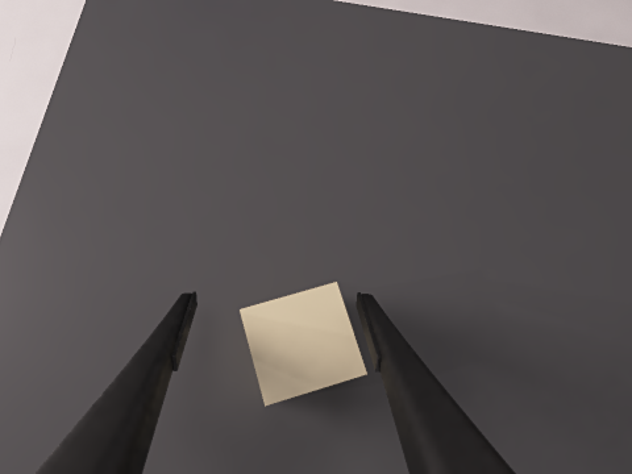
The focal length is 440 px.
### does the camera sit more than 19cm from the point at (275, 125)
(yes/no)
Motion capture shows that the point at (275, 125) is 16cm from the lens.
No

